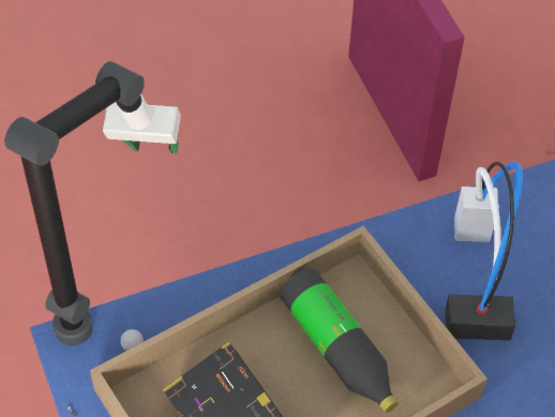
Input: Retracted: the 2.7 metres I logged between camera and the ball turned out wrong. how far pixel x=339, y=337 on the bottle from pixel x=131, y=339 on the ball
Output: ~0.39 metres
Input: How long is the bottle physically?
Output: ~0.32 metres
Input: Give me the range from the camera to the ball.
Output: ~2.36 metres
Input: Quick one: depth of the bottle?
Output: ~2.33 metres
